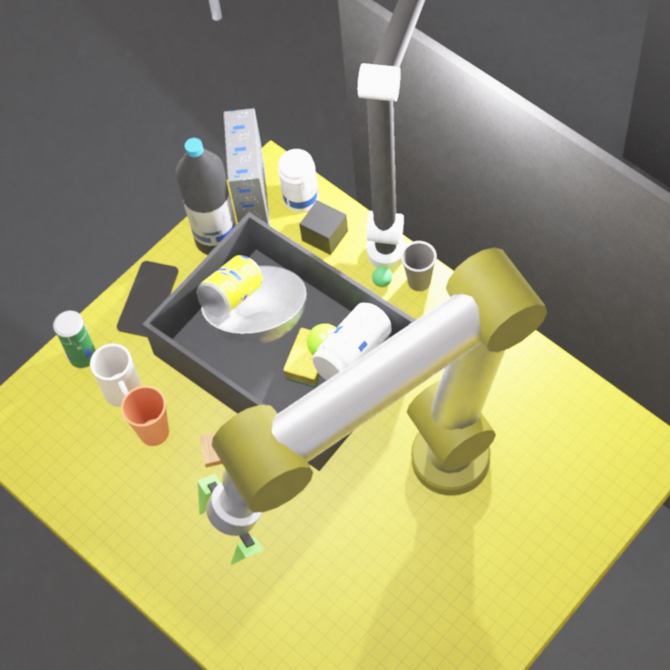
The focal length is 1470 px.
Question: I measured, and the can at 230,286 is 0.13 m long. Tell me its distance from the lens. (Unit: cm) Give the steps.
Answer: Physical span = 13.0 cm (your figure)
Edge pixels: (203, 308), (256, 264)
Span in the image = √((256 − 203)² + (308 − 264)²) = 69 px
Depth = focal length × physical span / span in the image = 1470 × 13.0 / 69 = 277.0 cm
